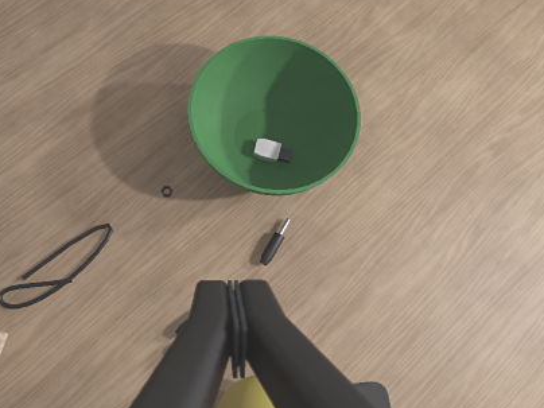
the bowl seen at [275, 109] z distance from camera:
45 cm
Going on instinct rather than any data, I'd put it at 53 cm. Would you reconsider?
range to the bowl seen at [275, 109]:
45 cm
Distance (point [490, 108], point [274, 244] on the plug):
27 cm
